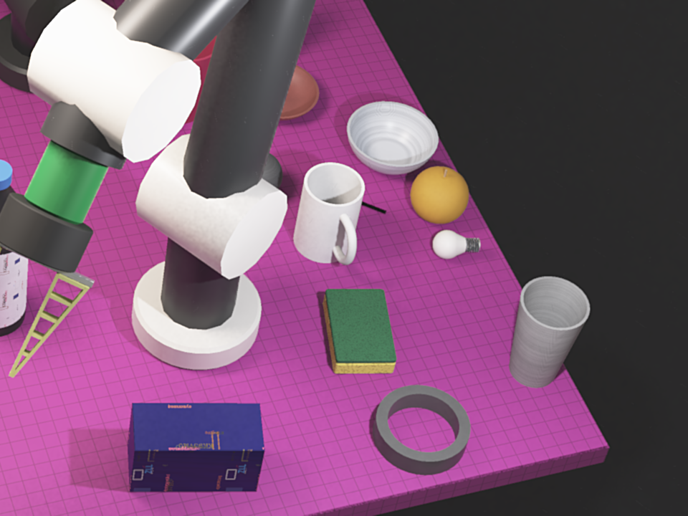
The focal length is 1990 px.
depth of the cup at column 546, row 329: 2.06 metres
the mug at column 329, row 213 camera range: 2.17 metres
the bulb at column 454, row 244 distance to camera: 2.24 metres
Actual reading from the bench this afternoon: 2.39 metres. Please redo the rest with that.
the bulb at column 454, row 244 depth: 2.39 metres
